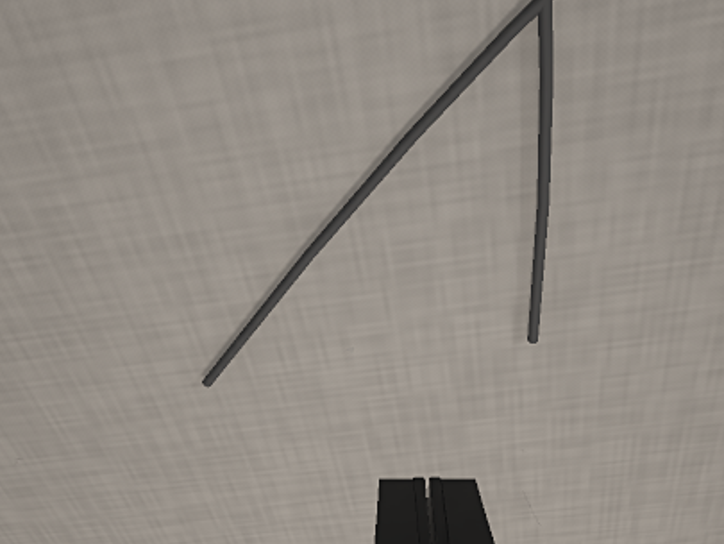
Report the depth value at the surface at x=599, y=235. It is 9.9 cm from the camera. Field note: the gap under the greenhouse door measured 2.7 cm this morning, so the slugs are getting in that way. 9.9 cm
